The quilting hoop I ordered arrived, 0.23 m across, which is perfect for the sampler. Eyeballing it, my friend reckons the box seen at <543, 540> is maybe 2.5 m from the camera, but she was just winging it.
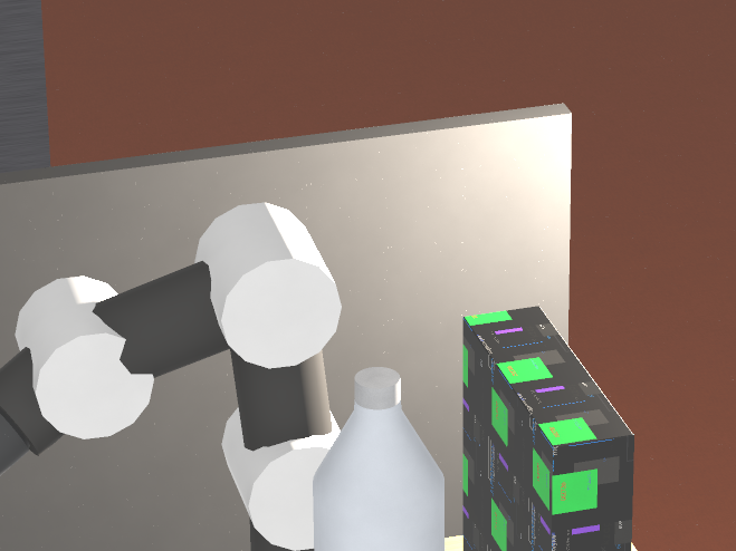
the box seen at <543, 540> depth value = 2.35 m
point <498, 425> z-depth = 2.41 m
